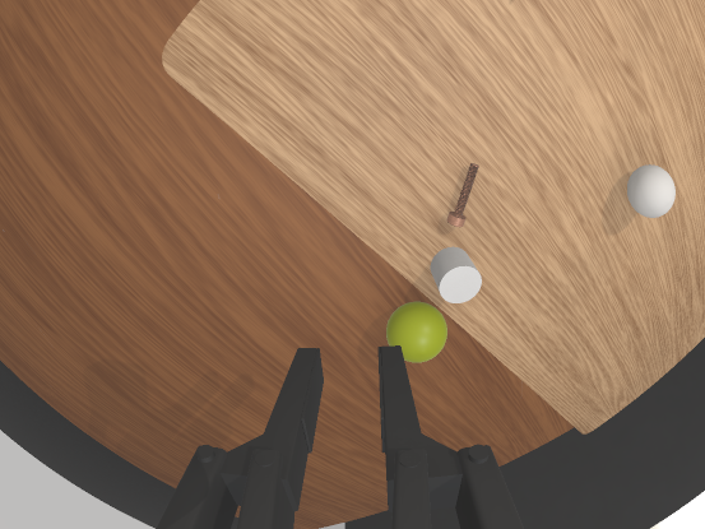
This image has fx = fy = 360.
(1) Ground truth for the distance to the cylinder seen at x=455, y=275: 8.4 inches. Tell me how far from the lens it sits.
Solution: 8.4 inches
